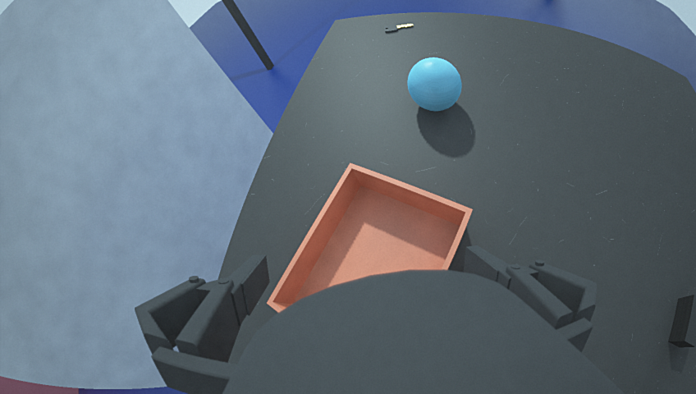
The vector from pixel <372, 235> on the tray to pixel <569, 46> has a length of 388mm.
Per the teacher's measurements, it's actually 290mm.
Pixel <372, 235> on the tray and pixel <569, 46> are 290mm apart.
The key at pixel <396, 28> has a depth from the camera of 236mm.
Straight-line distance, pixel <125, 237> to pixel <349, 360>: 439mm.
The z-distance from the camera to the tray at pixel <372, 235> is 149mm.
